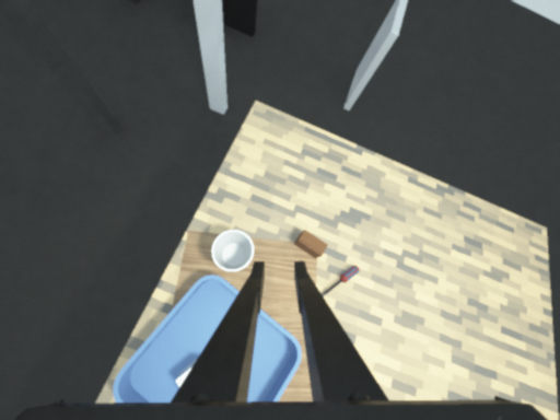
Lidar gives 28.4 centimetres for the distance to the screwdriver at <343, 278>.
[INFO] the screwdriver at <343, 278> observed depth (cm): 28.4
